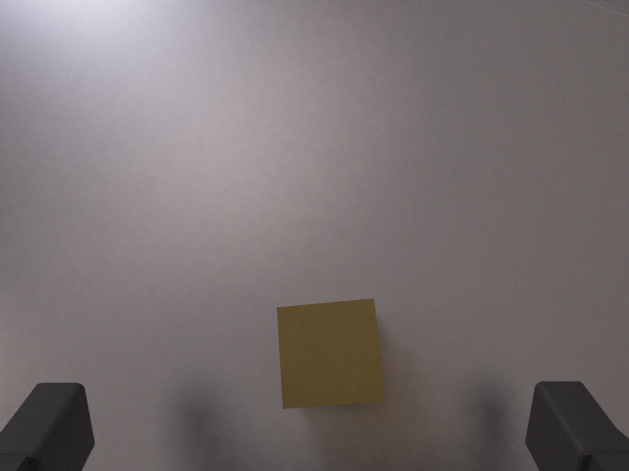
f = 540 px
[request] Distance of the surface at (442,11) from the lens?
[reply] 19.7 cm
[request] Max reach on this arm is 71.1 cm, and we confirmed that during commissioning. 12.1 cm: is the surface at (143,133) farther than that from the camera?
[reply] yep
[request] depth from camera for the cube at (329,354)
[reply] 14.2 cm
